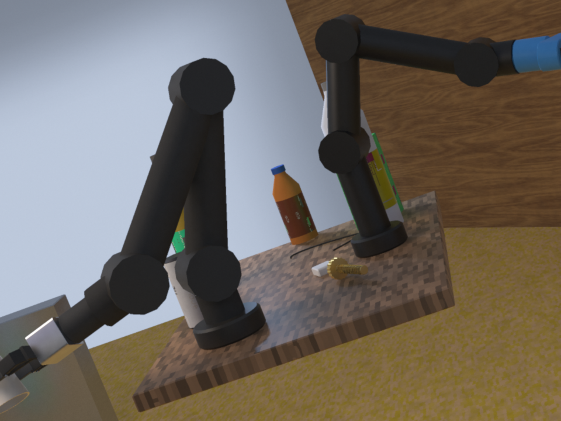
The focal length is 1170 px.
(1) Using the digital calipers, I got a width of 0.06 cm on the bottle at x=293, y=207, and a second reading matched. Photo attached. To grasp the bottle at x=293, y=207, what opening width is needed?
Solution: I think there's been a mix-up: it looks like 0.06 m, not 0.06 cm.
